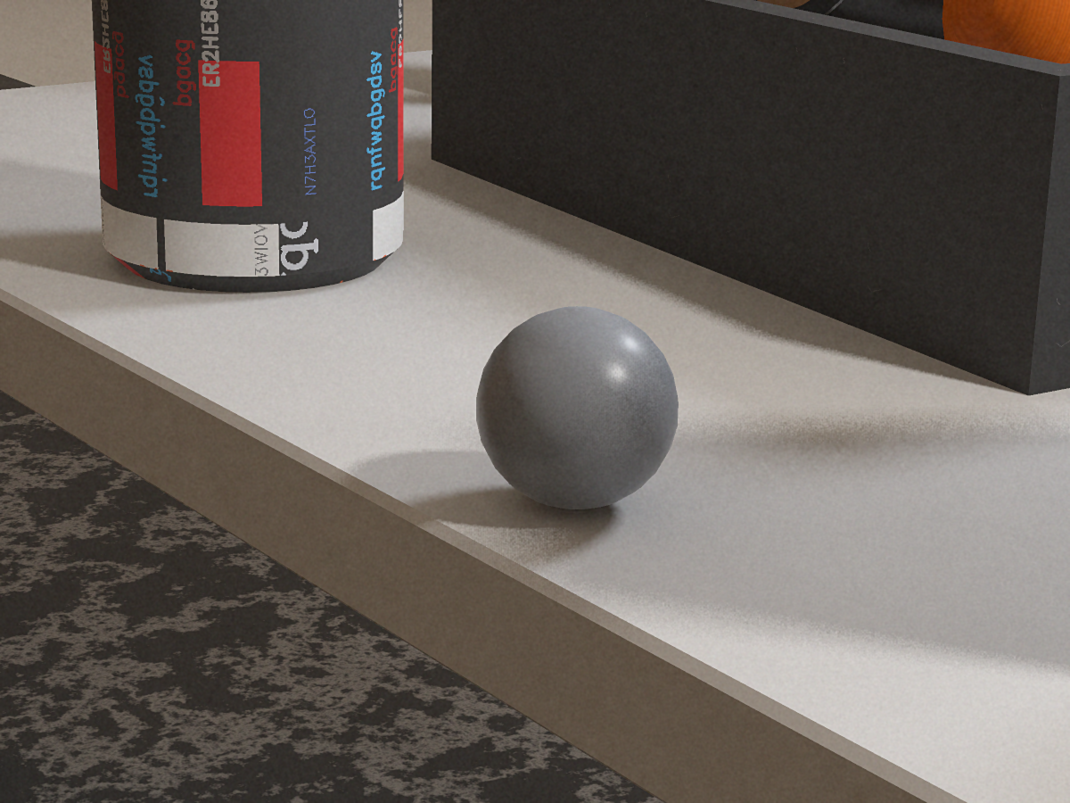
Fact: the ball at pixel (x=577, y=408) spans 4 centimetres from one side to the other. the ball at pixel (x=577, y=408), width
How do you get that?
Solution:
Actual span ≈ 4.0 cm (from the question)
No estimate is needed, so the answer is 4.0 cm.
